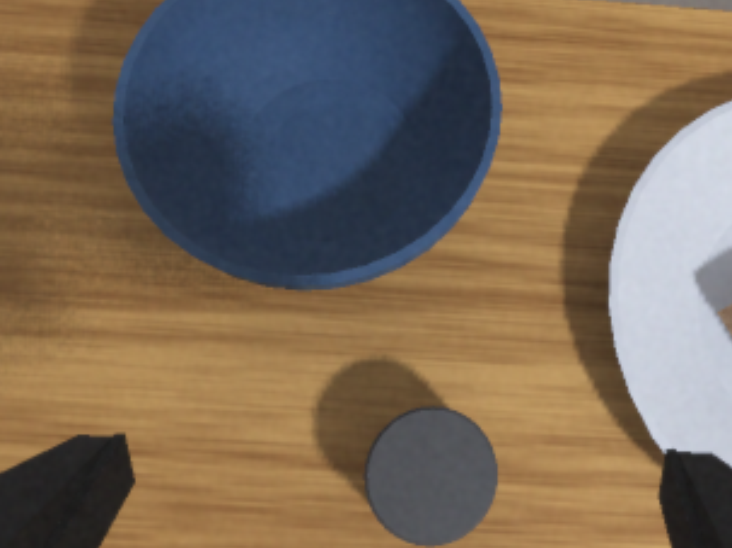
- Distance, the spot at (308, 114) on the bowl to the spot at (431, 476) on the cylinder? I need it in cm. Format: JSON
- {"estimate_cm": 13.3}
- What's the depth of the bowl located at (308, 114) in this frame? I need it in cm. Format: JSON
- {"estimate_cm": 28.4}
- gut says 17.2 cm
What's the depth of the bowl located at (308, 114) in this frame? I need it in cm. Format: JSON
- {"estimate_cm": 28.4}
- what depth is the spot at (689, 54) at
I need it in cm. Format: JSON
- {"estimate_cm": 28.4}
